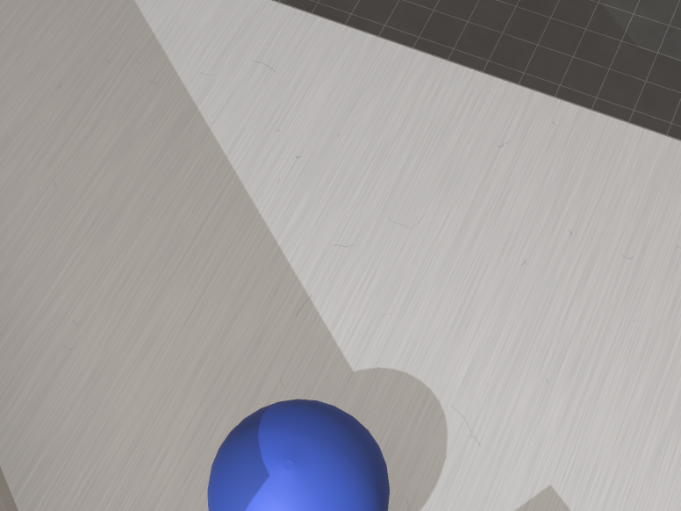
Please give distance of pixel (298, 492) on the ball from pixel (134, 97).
around 16 cm
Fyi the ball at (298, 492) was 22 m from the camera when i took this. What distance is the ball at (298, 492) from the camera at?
It looks closer to 22 cm, so I'd double-check that 22 m.
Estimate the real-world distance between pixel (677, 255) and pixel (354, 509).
around 12 cm
